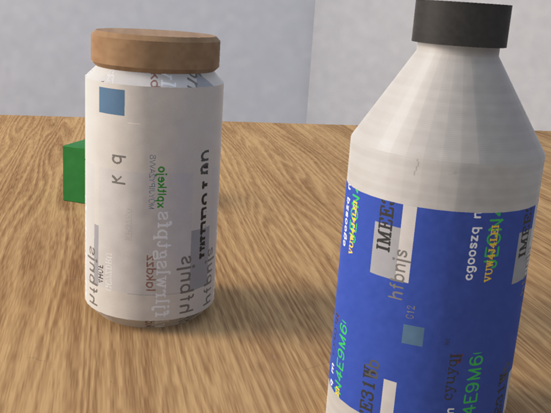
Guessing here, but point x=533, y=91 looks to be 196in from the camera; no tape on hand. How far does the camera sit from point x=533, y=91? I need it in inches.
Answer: 125in
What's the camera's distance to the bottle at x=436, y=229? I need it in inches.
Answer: 9in
